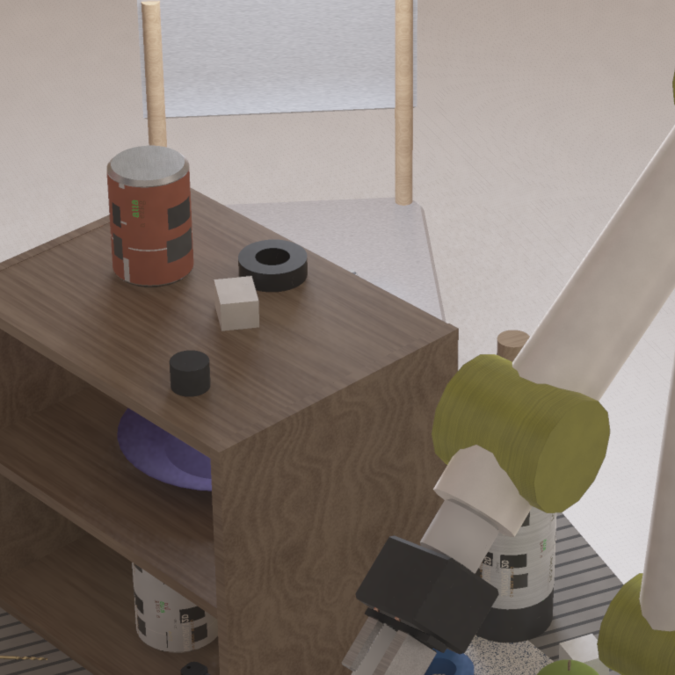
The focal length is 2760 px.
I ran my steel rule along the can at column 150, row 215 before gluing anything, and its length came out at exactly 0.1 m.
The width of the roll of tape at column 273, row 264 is 0.05 m.
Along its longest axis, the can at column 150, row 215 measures 0.1 m.
